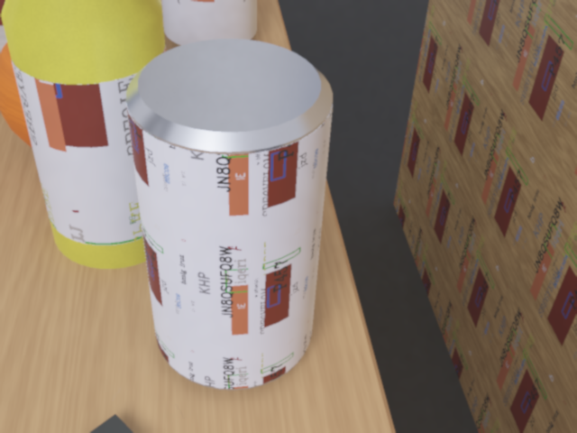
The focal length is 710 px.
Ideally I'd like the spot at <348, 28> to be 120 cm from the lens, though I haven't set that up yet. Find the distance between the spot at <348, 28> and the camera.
212.4 cm
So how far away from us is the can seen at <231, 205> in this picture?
21.7 cm
